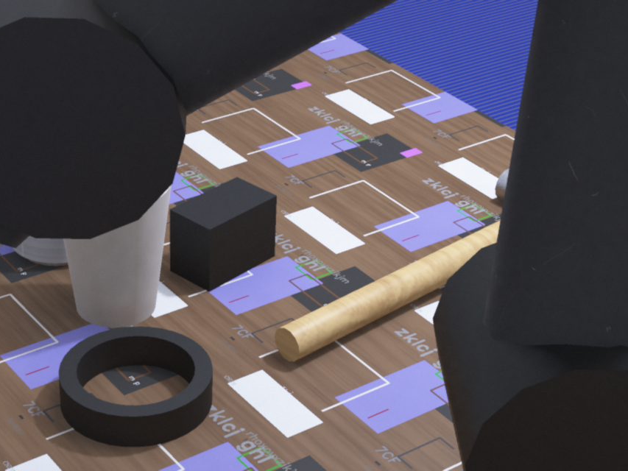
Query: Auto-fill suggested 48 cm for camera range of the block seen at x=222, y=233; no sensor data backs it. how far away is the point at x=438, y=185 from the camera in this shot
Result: 123.4 cm
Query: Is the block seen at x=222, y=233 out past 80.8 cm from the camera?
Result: Yes
